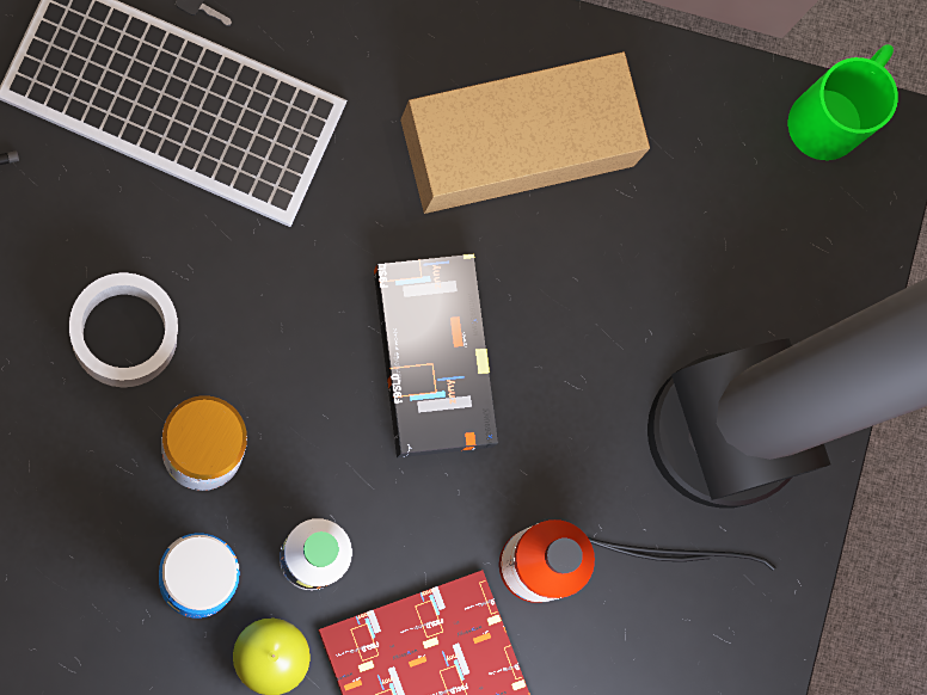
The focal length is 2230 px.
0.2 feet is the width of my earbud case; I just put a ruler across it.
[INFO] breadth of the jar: 0.2 feet
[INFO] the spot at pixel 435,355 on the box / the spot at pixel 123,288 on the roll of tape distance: 1 foot
